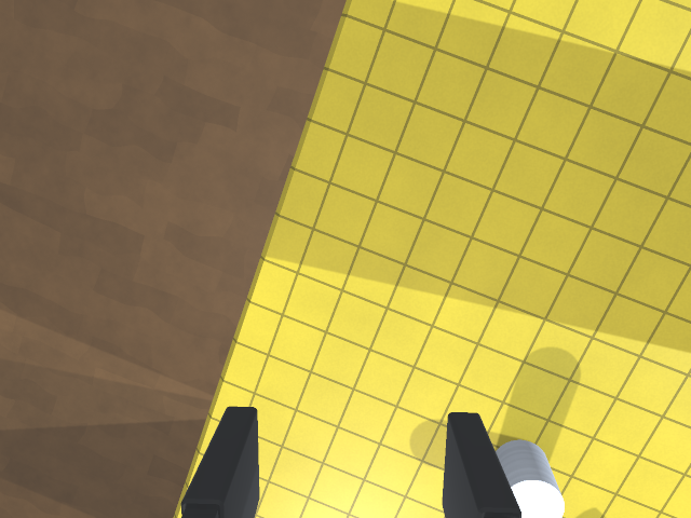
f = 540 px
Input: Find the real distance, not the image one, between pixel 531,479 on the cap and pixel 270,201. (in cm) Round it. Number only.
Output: 100
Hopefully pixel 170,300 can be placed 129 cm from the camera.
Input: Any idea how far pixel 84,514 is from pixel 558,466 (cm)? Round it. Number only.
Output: 152
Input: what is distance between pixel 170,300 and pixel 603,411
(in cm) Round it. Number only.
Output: 113
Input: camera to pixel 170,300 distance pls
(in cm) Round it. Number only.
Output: 120
